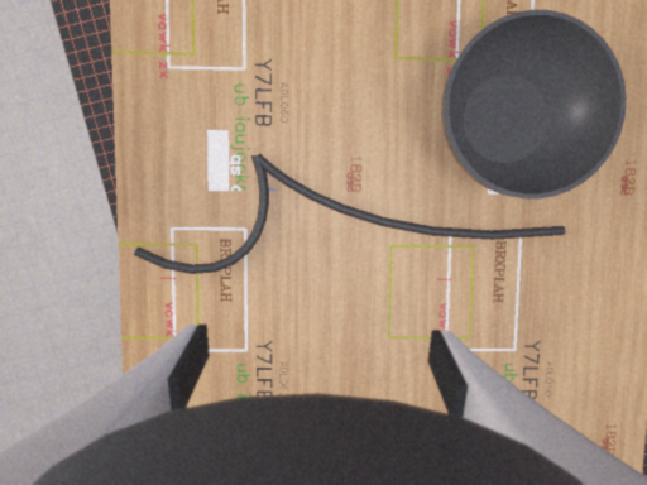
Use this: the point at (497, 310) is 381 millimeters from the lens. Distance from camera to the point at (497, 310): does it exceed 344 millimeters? yes
